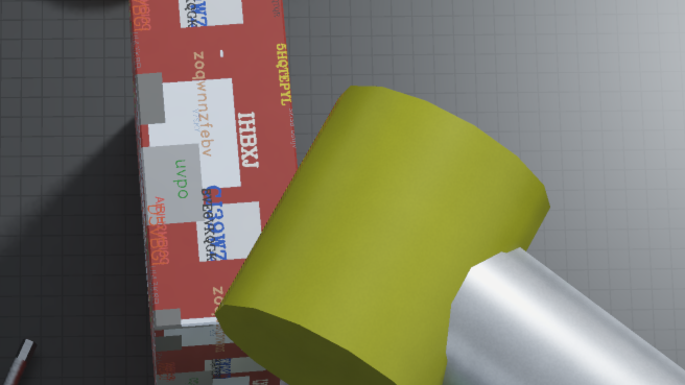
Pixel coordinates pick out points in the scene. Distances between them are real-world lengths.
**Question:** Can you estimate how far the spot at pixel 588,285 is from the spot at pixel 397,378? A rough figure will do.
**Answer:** 57cm

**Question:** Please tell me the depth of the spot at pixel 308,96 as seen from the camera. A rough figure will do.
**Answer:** 169cm

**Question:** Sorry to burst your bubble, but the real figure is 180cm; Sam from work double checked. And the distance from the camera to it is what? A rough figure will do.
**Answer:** 180cm

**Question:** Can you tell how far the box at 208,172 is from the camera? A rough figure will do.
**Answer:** 155cm

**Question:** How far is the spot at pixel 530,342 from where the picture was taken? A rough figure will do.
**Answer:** 119cm

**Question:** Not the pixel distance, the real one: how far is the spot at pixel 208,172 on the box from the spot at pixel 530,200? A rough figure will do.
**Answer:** 37cm

